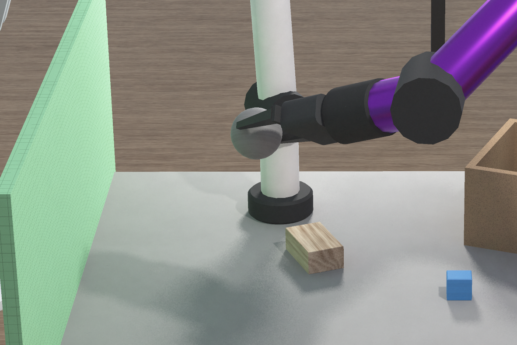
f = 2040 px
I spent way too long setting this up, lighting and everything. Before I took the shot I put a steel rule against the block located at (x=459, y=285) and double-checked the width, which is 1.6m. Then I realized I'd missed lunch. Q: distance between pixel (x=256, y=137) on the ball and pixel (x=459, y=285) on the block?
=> It comes to 0.36m.
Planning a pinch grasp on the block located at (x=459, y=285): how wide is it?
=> I think there's been a mix-up: it looks like 0.03m, not 1.6m.
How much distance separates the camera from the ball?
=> Maybe 2.59m.
